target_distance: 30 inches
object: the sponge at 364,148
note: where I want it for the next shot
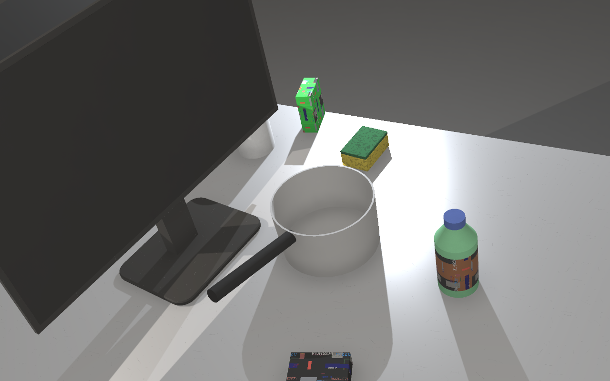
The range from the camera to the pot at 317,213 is 48 inches.
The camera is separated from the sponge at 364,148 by 51 inches.
